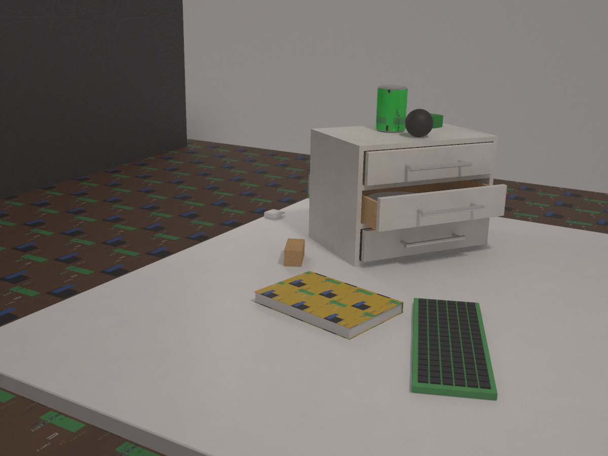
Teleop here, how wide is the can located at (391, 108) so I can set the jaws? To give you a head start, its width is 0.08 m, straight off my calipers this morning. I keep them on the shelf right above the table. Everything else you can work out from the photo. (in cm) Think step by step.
Real size ~ 8.0 cm (as stated)
There's nothing to calculate: the width is 8.0 cm.
